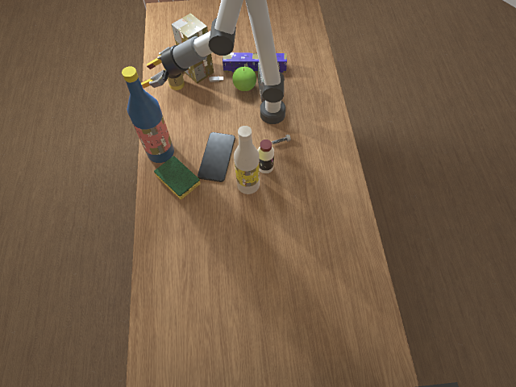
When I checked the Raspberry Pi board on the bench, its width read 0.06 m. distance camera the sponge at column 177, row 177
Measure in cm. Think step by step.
True span ≈ 7.3 cm
Opposite edges: (167, 186), (186, 167)
Apparent span = √((186 - 167)² + (186 - 167)²) = 27 px
Focal length ≈ 400 px
Depth = focal length × true span / apparent span = 400 × 7.3 / 27 = 108.1 cm
